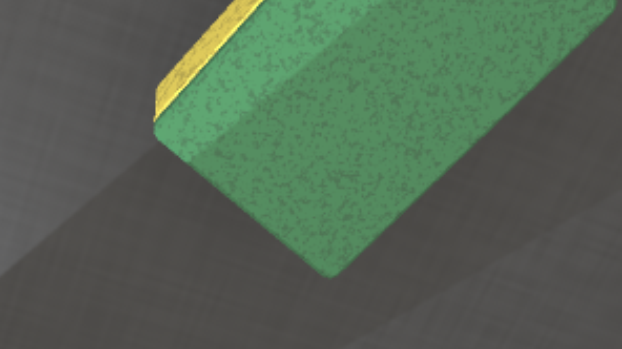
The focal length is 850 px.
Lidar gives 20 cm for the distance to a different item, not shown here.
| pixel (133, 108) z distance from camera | 21 cm |
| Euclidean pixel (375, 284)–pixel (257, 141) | 8 cm |
